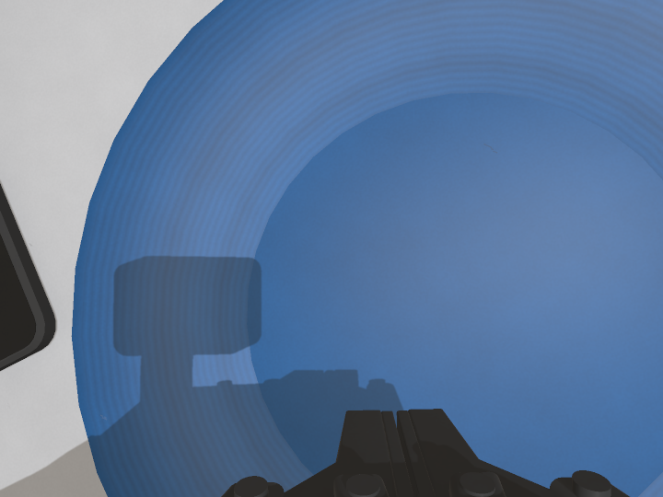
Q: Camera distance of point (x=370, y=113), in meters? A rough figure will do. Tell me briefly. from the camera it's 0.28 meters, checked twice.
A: No need to estimate: it's 0.28 meters.
